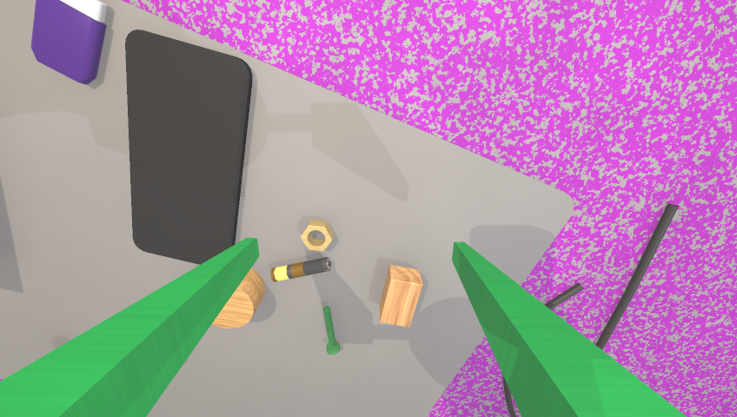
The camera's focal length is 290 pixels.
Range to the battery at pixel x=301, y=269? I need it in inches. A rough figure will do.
About 8 inches from the camera.
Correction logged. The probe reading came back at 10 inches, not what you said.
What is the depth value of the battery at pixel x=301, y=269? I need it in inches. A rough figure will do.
The depth is 10 inches.
